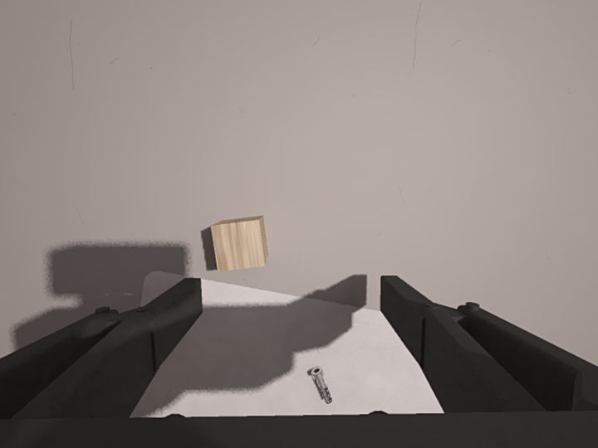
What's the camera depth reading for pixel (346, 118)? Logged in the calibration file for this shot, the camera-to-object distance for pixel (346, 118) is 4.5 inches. 4.5 inches
